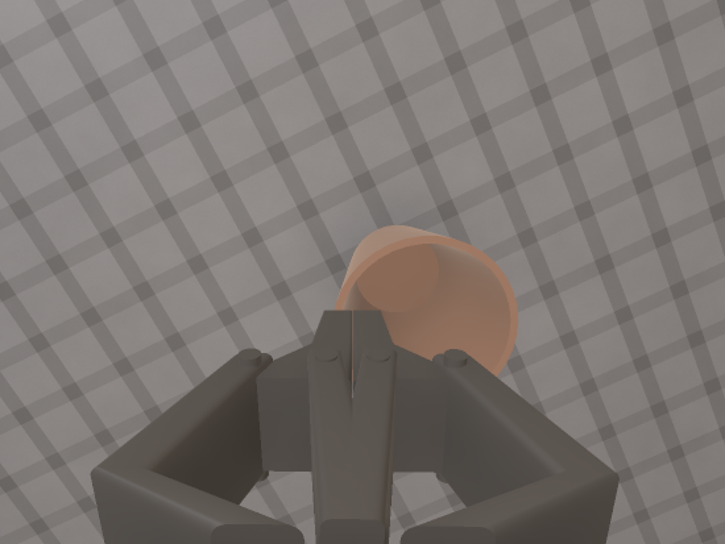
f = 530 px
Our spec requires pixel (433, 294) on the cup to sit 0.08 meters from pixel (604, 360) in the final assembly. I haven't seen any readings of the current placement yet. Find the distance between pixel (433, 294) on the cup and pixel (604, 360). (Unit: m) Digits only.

0.11

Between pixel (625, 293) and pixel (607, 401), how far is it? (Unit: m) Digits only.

0.07

